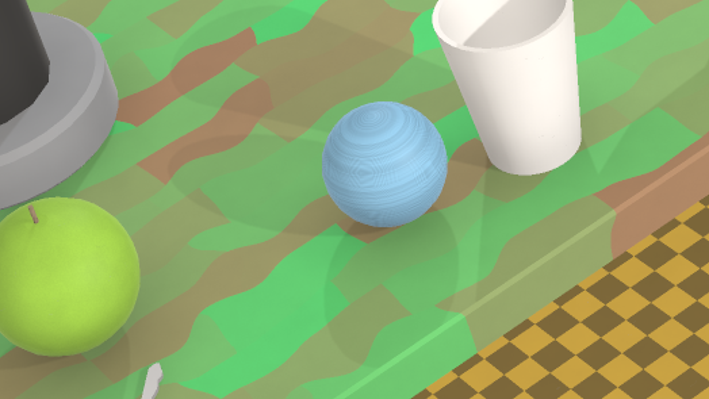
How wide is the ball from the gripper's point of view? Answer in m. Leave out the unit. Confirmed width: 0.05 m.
0.05
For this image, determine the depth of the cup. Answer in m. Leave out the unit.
1
